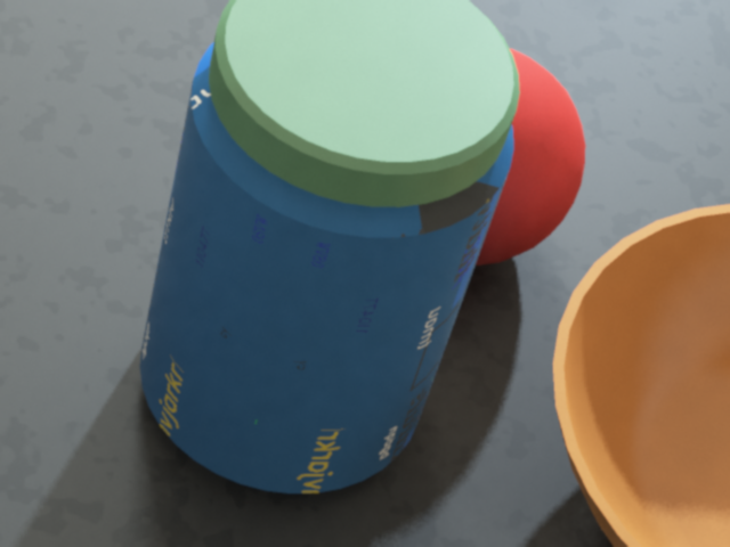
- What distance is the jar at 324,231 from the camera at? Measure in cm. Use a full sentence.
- The distance between the lens and the jar at 324,231 is 48.8 cm.
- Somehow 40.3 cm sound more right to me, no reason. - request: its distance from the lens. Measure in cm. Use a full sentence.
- The depth at the jar at 324,231 is 48.8 cm.
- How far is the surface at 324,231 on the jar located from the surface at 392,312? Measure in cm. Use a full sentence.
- As the crow flies, the surface at 324,231 on the jar to the surface at 392,312 is 3.6 cm.
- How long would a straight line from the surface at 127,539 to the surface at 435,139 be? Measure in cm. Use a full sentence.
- A straight line from the surface at 127,539 to the surface at 435,139 would be 14.3 cm long.
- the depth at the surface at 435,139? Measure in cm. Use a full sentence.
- The surface at 435,139 sits 48.5 cm from the camera.
